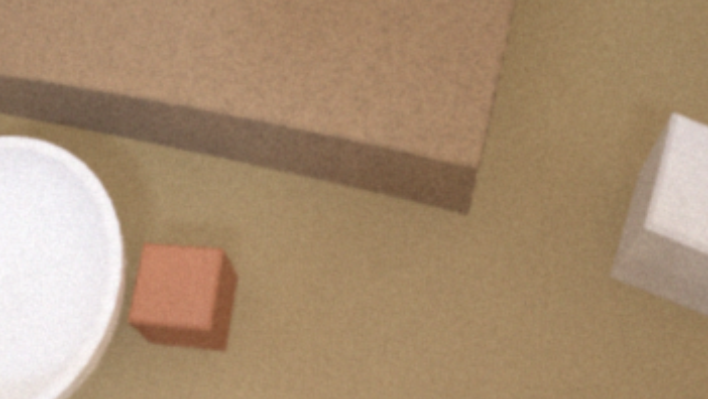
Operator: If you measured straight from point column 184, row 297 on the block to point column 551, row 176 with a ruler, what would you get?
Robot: 0.106 m or so.
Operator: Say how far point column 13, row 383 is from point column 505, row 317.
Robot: Around 0.132 m, point to point.
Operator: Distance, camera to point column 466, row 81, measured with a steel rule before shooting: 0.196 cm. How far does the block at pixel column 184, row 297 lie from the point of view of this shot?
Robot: Approximately 0.181 m.
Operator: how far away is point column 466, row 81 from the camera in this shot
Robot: Roughly 0.196 m. The 0.196 cm figure must have the wrong number or unit.
